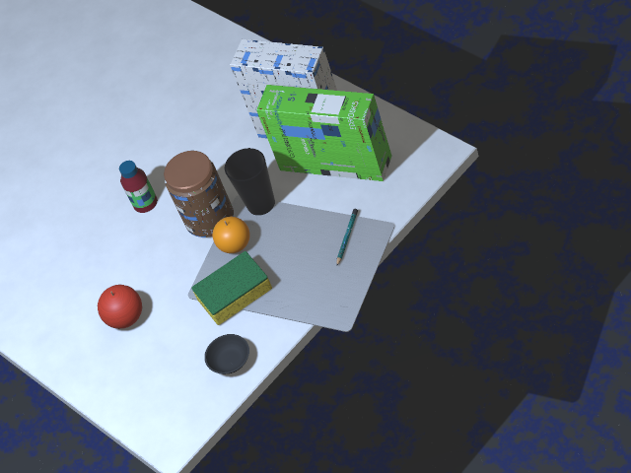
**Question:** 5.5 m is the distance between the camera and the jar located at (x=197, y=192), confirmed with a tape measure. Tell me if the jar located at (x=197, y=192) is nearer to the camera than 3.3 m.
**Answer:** No

